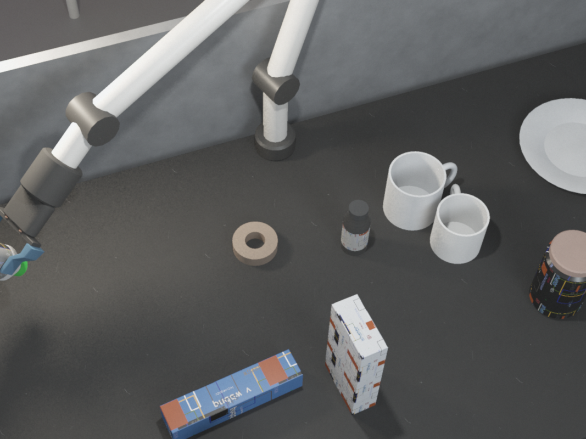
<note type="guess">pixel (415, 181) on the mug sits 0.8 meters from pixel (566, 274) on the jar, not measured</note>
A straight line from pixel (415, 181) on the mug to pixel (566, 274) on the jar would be 0.3 meters long.
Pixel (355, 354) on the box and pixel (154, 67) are 0.5 meters apart.
